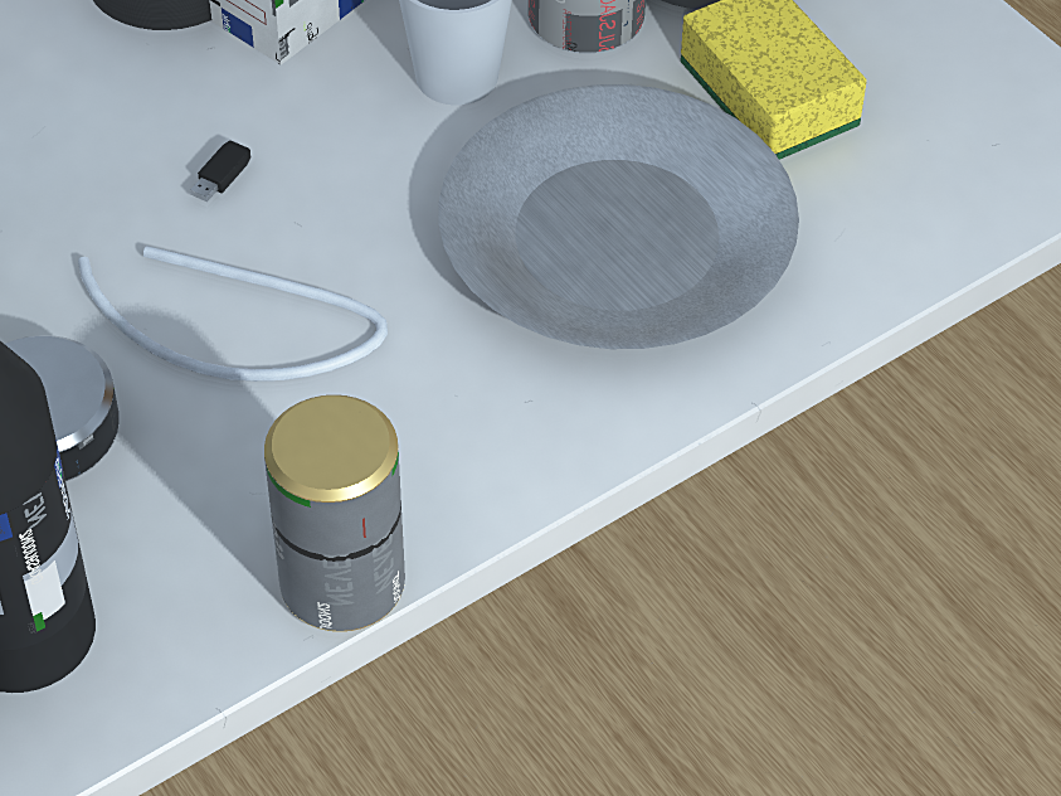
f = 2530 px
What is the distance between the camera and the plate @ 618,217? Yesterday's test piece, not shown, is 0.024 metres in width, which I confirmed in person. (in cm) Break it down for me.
Real size ≈ 20.8 cm
Endpoints: (439, 216), (798, 216)
Size in pixels = 798 − 439 = 359 px
Distance = focal length × real size ÷ size in pixels = 2530 × 20.8 ÷ 359 = 146.6 cm
